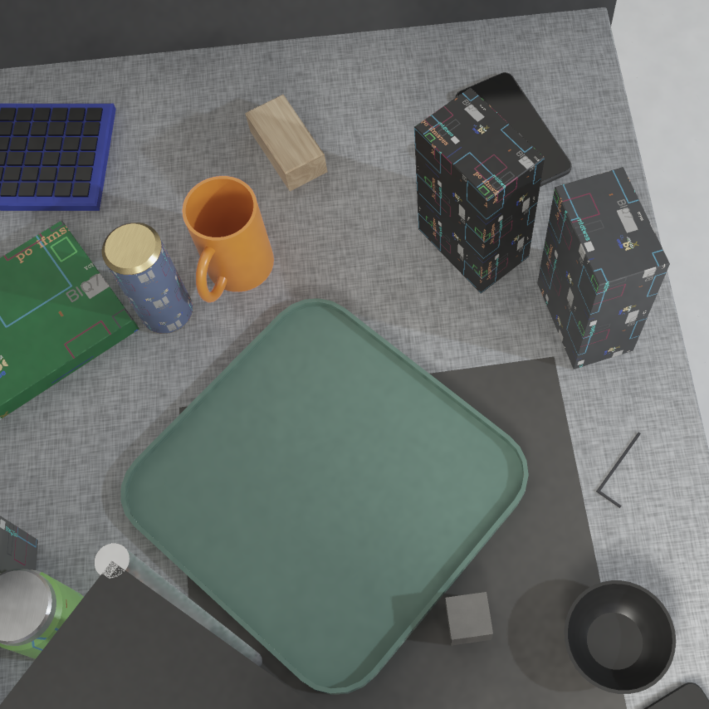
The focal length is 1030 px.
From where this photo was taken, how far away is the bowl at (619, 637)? 896 millimeters.
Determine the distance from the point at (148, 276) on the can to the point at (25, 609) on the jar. That's roughly 298 millimeters.
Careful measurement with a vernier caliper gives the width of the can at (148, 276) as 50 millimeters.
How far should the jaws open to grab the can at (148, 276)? 50 millimeters
